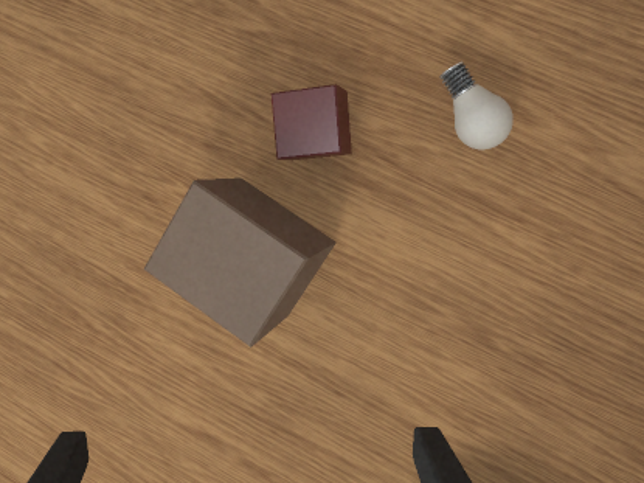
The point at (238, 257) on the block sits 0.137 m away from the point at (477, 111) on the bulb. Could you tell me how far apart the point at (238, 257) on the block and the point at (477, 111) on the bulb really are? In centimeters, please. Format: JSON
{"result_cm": 13.7}

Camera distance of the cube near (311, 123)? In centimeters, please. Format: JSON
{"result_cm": 33.4}

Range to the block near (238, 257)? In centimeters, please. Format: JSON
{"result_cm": 30.9}

